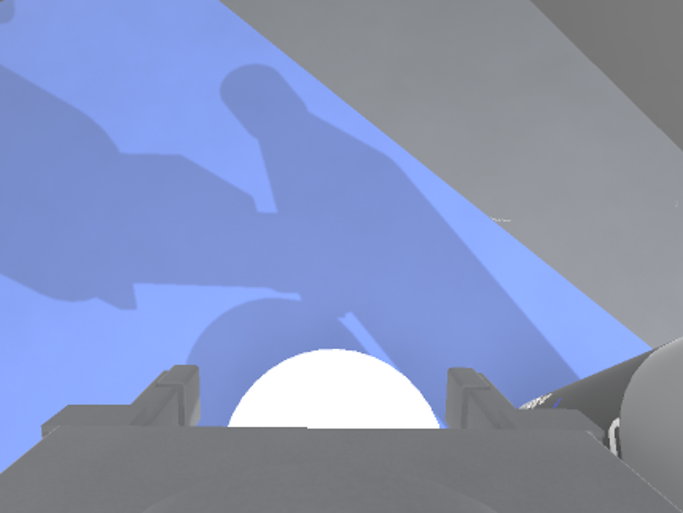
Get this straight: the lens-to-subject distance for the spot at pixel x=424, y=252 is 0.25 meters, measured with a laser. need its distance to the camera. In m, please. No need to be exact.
0.25 meters.
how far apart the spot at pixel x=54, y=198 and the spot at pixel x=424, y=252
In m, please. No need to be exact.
Around 0.21 meters.
